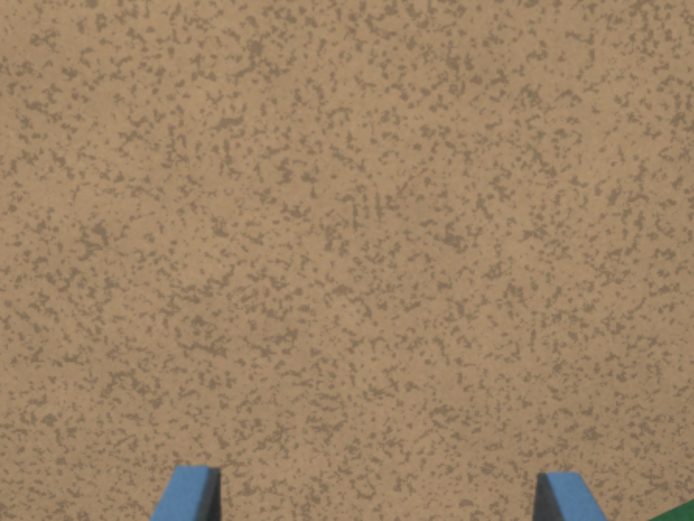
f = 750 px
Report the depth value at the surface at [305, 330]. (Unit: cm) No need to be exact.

20 centimeters

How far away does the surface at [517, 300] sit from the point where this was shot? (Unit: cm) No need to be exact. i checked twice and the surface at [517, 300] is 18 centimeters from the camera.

18 centimeters

